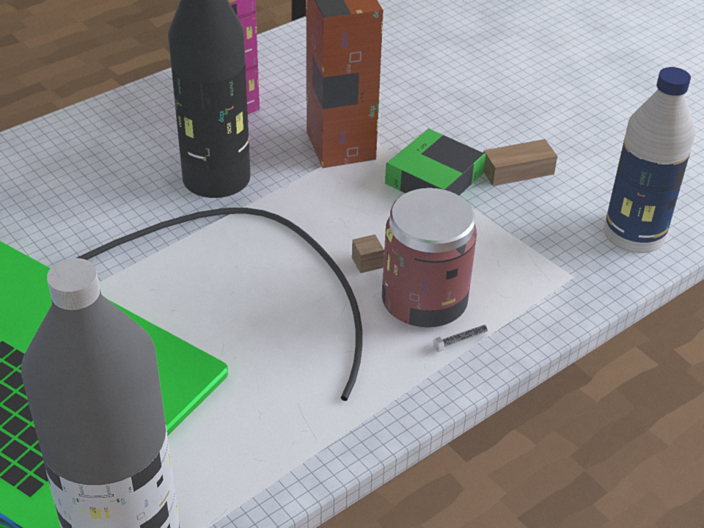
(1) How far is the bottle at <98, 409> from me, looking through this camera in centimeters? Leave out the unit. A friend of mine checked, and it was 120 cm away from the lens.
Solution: 120
